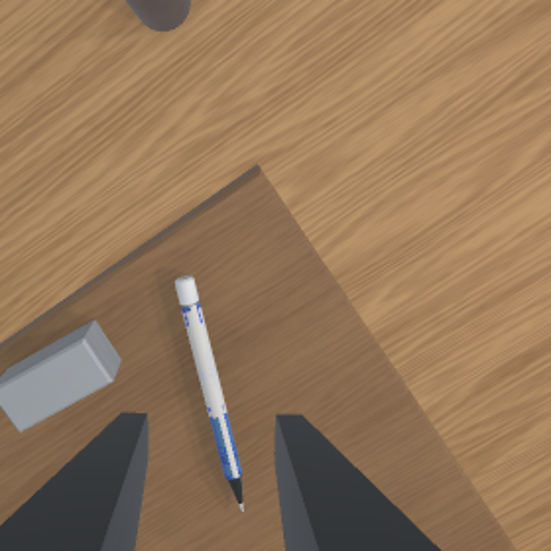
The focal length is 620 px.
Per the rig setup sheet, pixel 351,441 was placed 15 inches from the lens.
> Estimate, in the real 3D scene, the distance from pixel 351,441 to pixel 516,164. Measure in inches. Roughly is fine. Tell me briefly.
It comes to 43 inches.
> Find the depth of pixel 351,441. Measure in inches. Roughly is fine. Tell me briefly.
Depth: 15 inches.
